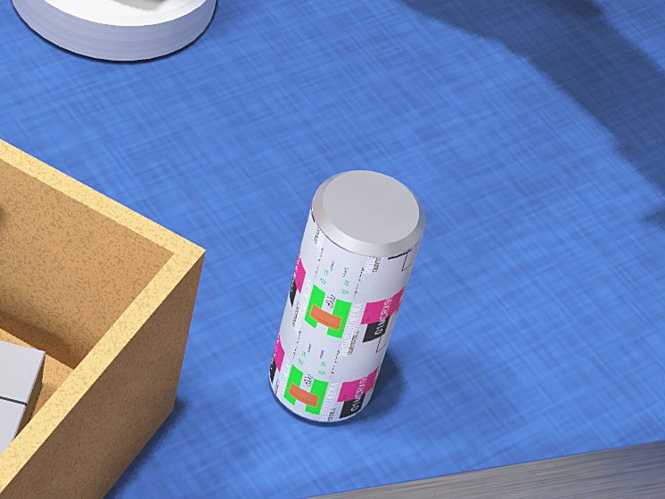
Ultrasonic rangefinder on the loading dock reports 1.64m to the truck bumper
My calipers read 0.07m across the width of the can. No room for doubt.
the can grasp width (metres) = 0.07
